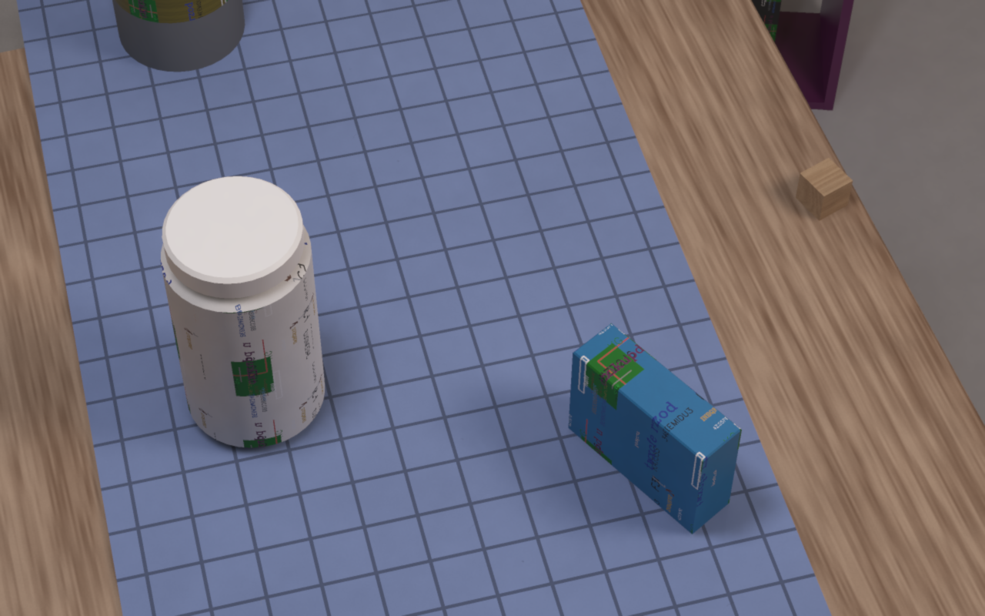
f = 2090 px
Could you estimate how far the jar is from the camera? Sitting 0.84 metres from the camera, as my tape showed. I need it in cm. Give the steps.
Depth = 84.0 cm (as stated)
Answer: 84.0 cm
